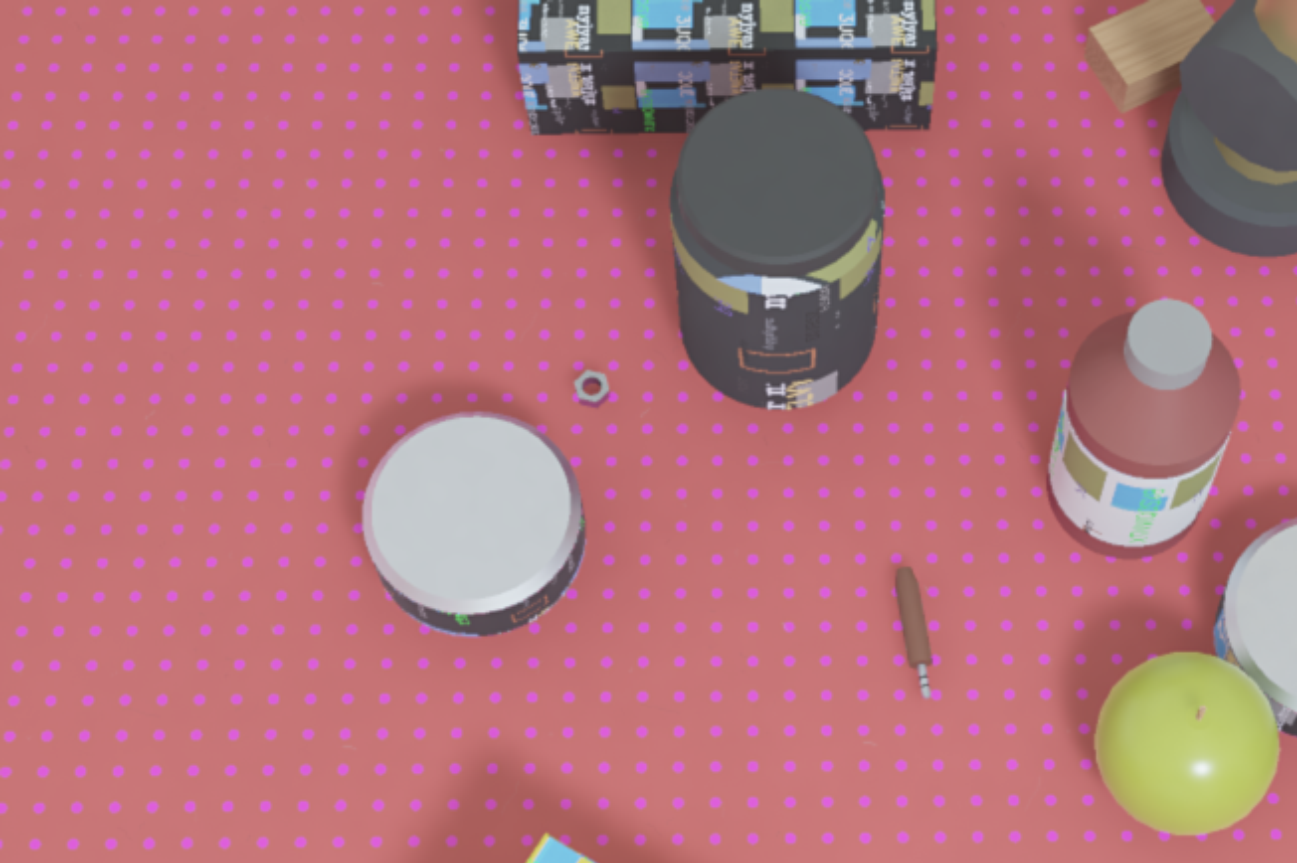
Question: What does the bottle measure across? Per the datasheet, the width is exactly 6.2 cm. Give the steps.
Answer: True span ≈ 6.2 cm (your figure)
There's nothing to calculate: the width is 6.2 cm.
